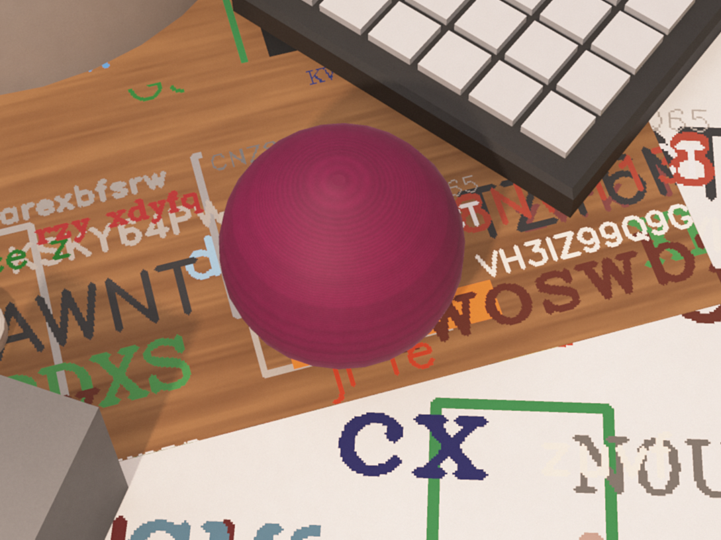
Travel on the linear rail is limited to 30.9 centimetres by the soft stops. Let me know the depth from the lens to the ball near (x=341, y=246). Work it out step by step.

Physical size ~ 6.5 cm
Edge pixels: (219, 231), (463, 260)
Apparent size = sqrt((463 - 219)**2 + (260 - 231)**2) = 246 px
Focal length ~ 1630 px
Distance from the camera = focal length * physical size / apparent size = 1630 * 6.5 / 246 = 43.1 cm
